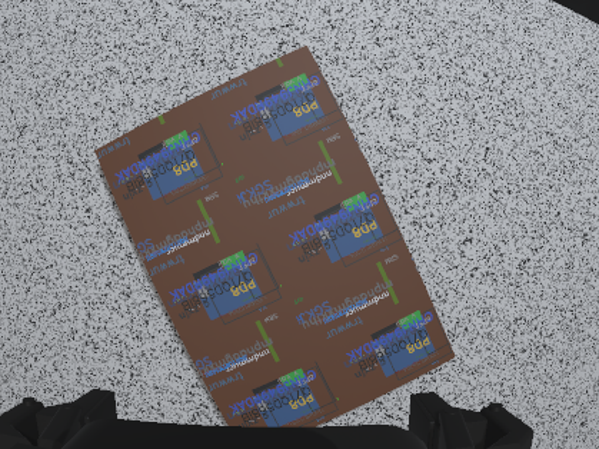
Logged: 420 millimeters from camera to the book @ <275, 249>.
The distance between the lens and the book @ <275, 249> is 420 millimeters.
